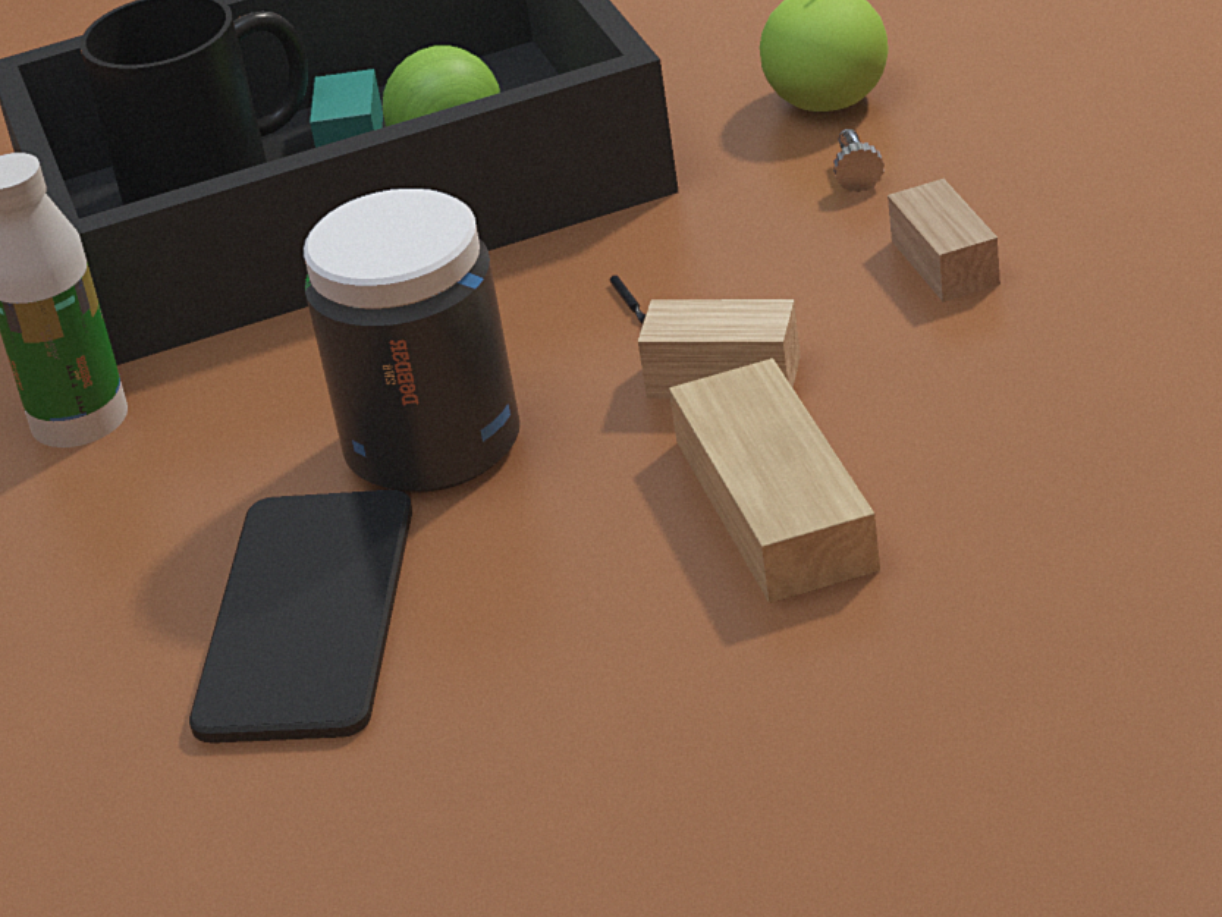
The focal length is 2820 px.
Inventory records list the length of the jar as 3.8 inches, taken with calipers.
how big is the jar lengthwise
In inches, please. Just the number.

3.8

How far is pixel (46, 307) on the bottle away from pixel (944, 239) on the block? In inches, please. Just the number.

11.9

